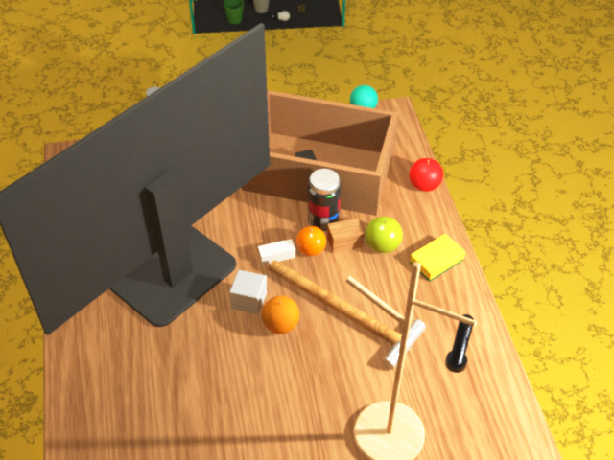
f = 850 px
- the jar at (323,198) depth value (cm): 170
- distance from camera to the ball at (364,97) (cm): 197.2
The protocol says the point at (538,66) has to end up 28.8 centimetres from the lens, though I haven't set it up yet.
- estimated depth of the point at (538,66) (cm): 346.3
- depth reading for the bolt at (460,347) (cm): 118.9
